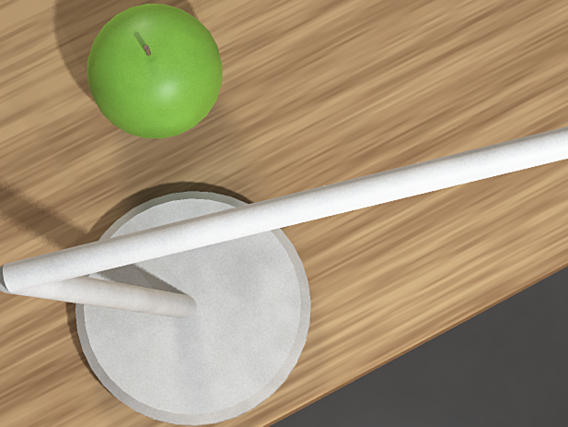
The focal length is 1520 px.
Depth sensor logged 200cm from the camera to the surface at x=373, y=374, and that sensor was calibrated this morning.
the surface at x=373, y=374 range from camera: 200cm
